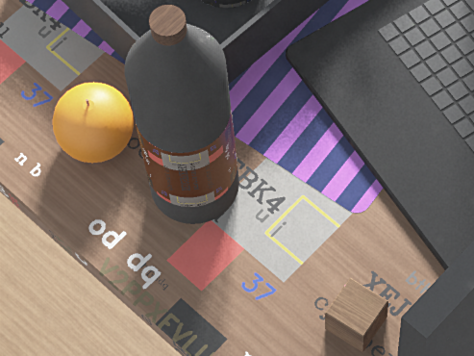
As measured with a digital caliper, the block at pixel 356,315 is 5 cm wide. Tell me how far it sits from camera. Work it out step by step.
Actual size ≈ 5.0 cm, as given
Edges: (334, 300), (378, 329)
Apparent size = √((378 - 334)² + (329 - 300)²) = 53 px
Focal length ≈ 1680 px
Depth = focal length × actual size / apparent size = 1680 × 5.0 / 53 = 158.5 cm
